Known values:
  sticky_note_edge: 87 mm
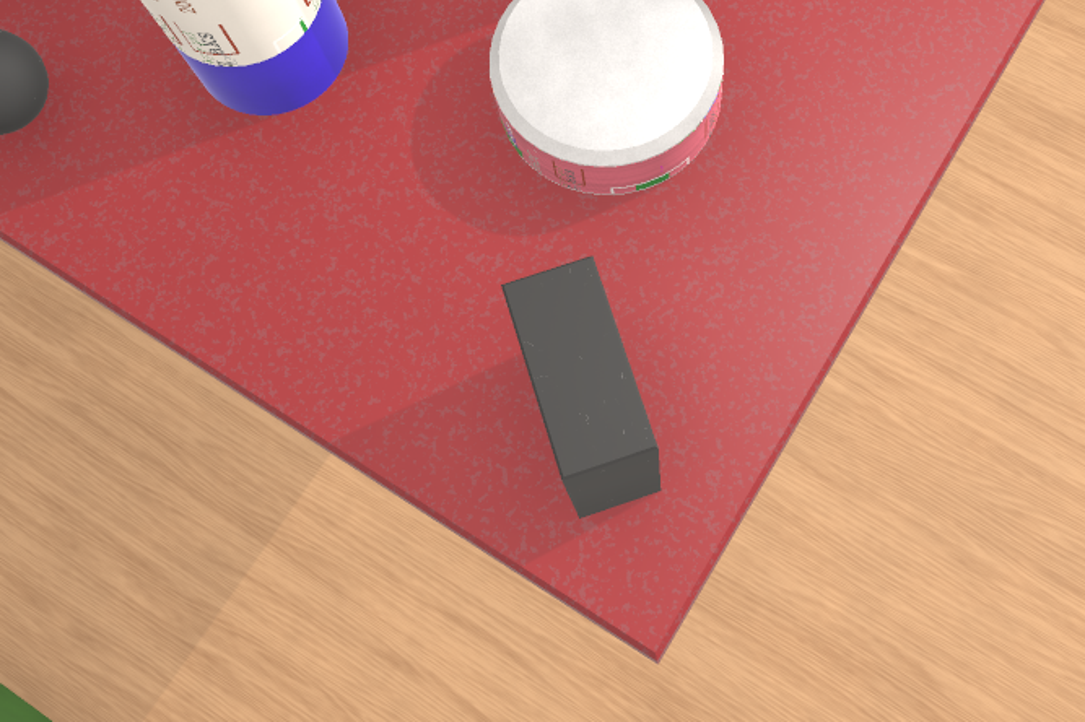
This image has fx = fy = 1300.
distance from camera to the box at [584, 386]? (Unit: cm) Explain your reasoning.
Physical size ≈ 2.9 cm
Opposite edges: (537, 402), (631, 371)
Apparent size = √((631 - 537)² + (402 - 371)²) = 99 px
Depth = focal length × physical size / apparent size = 1300 × 2.9 / 99 = 38.1 cm
